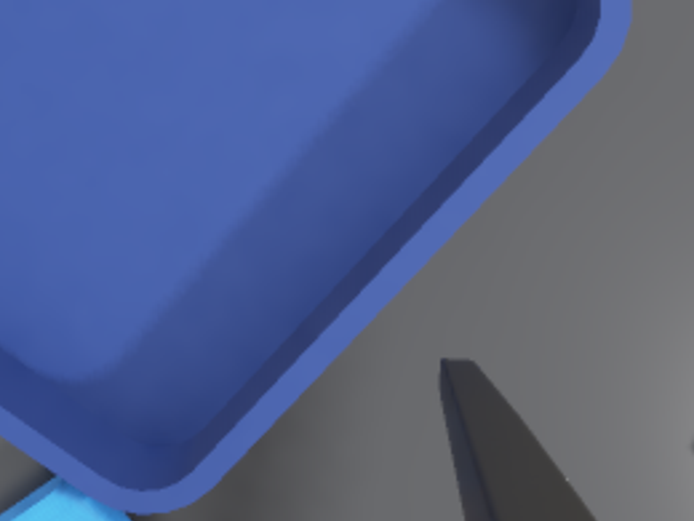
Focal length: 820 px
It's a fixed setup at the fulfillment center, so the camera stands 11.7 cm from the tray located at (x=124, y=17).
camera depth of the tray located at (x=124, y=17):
11.7 cm
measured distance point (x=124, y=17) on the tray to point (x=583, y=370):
9.4 cm
